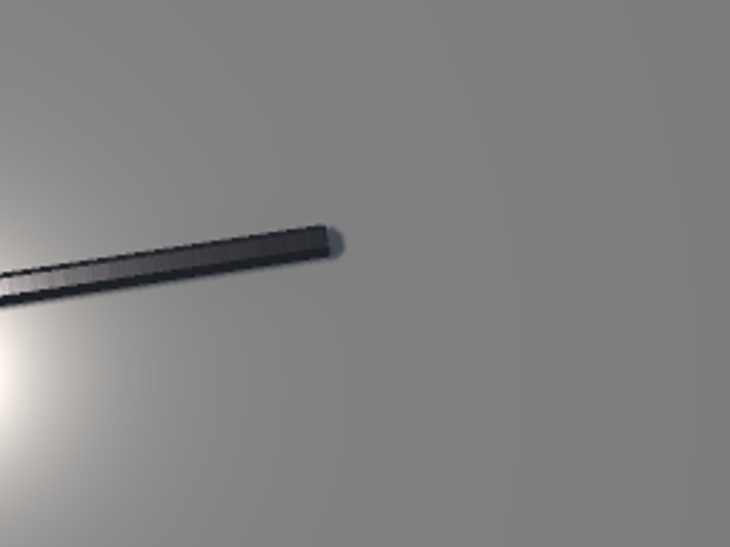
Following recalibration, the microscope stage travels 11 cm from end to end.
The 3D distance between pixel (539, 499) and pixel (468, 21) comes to 7 cm.
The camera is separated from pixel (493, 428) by 14 cm.
